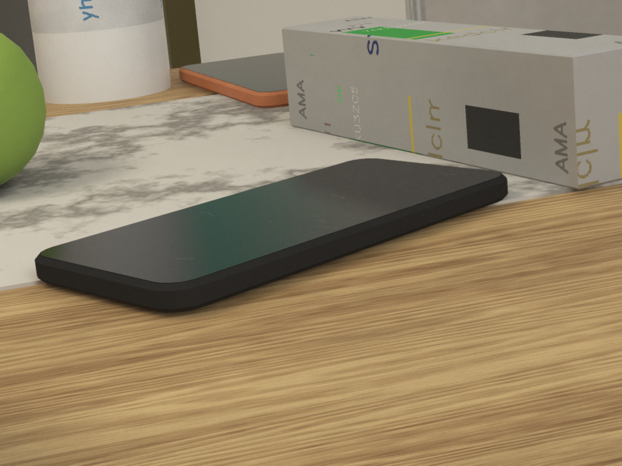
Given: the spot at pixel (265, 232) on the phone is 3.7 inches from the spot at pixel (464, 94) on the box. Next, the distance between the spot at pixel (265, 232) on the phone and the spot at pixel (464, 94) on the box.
A straight line from the spot at pixel (265, 232) on the phone to the spot at pixel (464, 94) on the box would be 3.7 inches long.
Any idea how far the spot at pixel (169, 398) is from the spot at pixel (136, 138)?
Taking depth into account, the spot at pixel (169, 398) and the spot at pixel (136, 138) are 9.7 inches apart.
